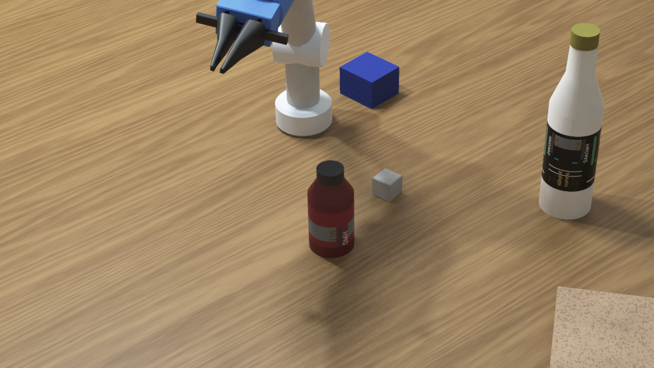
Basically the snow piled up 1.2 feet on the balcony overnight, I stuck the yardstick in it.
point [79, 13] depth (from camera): 6.1 feet
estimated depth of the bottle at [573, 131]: 4.5 feet
